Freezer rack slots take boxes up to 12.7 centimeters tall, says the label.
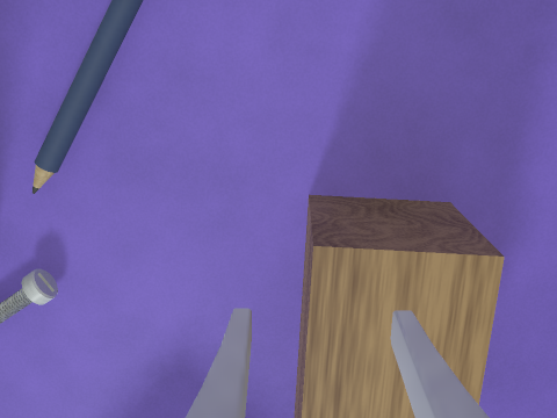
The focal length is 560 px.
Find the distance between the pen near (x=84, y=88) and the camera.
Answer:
Approx. 16.7 centimeters.
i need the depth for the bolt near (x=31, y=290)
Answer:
Approx. 18.2 centimeters.
